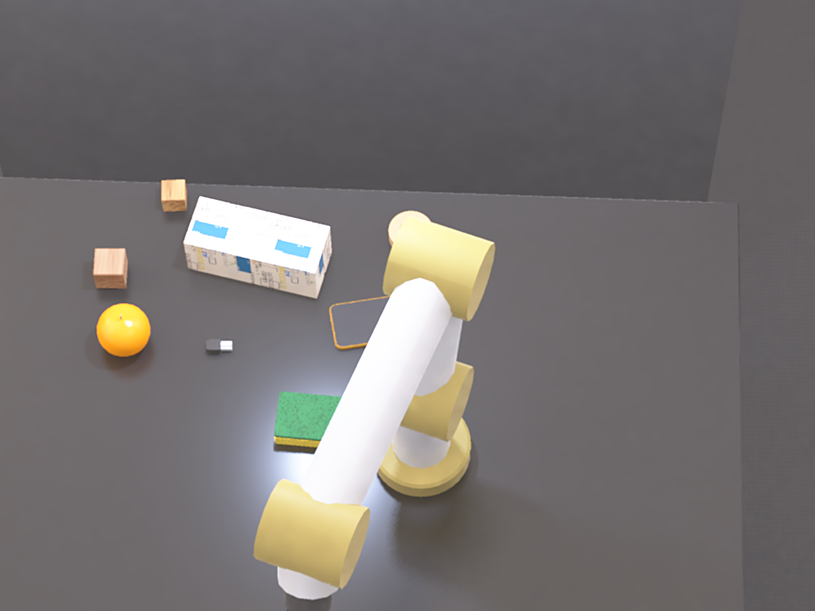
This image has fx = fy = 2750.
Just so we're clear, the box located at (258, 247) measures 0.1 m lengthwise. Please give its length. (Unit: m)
Based on your figure, 0.1 m.
